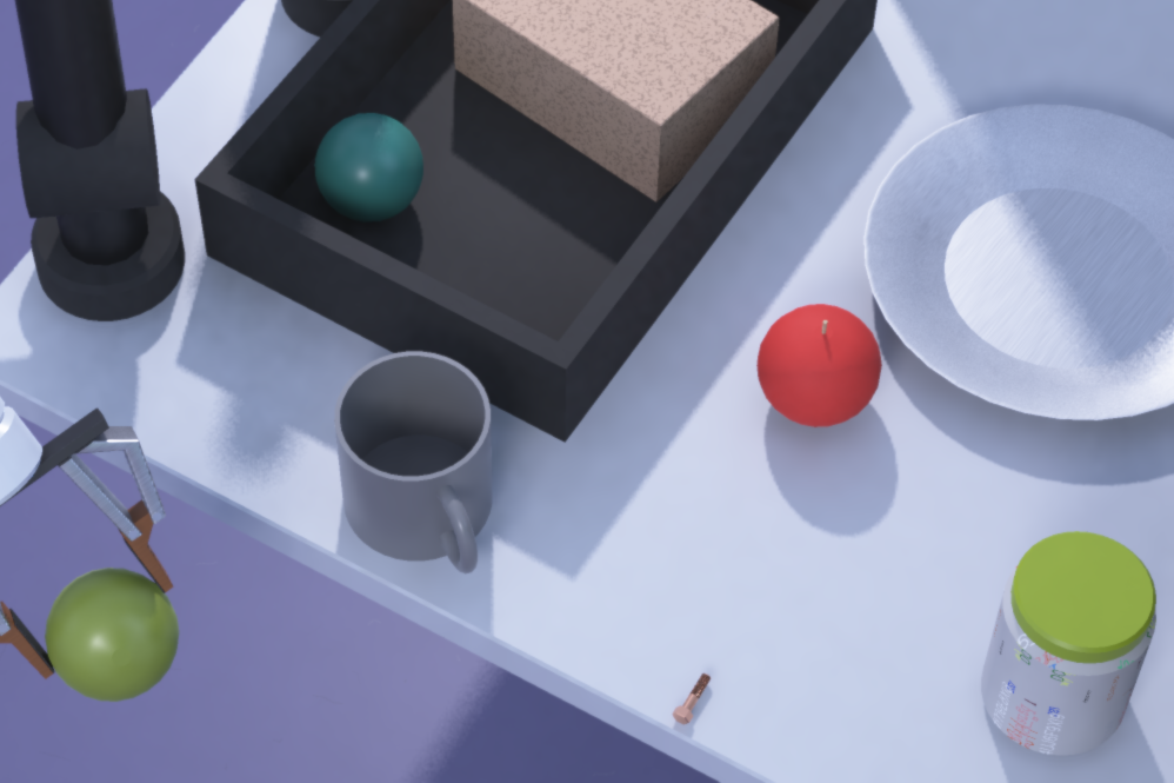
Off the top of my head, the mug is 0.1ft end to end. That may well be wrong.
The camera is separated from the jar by 4.7ft.
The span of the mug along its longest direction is 0.4ft.
